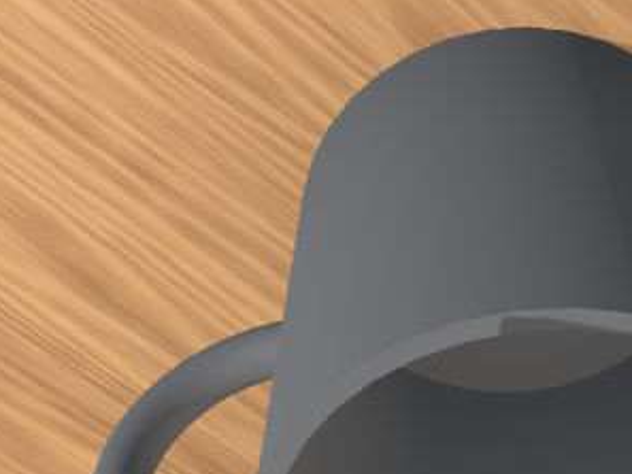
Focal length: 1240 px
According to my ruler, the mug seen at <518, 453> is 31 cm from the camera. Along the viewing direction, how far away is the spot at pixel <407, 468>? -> 29.7 cm
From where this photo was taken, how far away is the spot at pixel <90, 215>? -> 31.8 cm
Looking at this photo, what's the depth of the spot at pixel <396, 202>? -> 23.3 cm
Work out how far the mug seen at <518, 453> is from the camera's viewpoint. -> 31 cm
